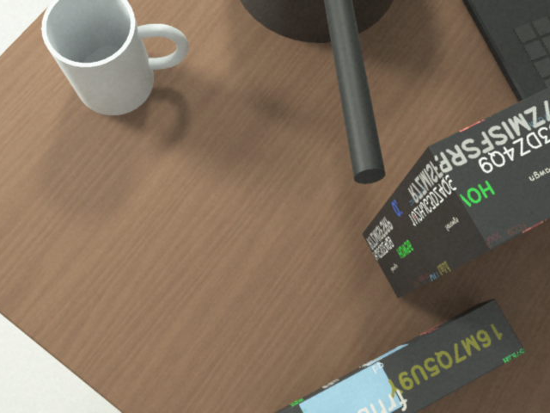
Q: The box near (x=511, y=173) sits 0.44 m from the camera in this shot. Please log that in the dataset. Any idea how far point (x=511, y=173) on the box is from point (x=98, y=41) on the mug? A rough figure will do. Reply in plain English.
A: Straight line: 0.53 m.
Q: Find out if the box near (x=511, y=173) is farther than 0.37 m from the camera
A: Yes
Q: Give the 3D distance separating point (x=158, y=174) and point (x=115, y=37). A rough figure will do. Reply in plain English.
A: 0.18 m
